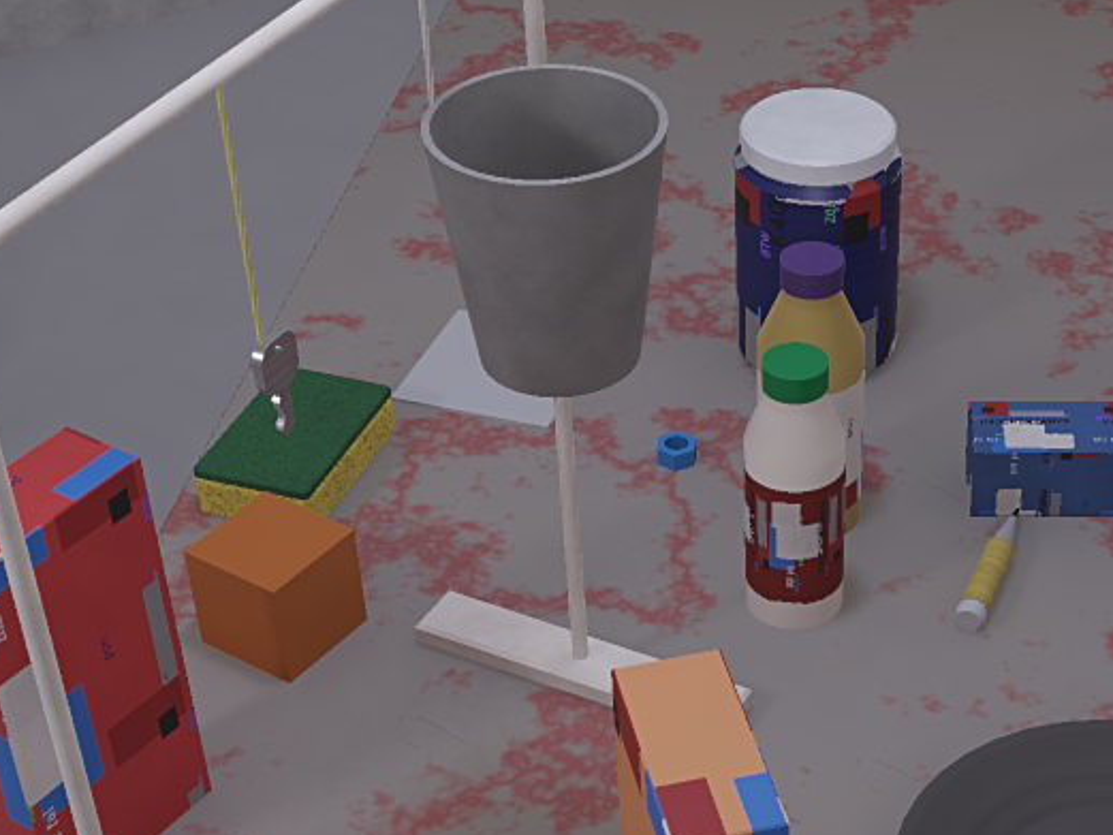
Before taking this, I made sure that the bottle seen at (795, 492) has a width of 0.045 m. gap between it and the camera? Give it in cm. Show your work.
Real size = 4.5 cm (as stated)
Endpoints: (744, 485), (844, 485)
Size in the image = 844 - 744 = 100 px
Focal length ~ 2390 px
Depth = focal length * real size / size in the image = 2390 * 4.5 / 100 = 107.5 cm
